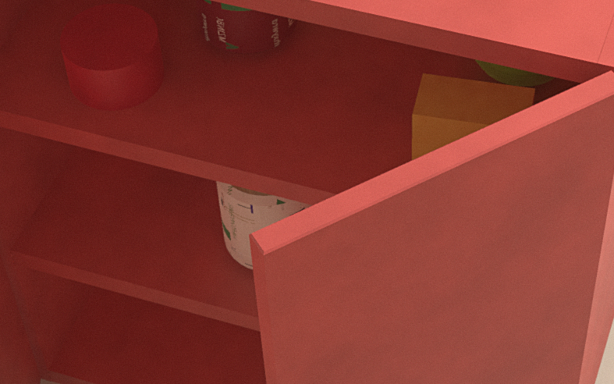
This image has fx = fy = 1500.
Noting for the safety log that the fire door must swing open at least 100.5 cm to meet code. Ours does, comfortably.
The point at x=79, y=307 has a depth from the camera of 121 cm.
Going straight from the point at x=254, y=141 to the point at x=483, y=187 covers 23 cm.
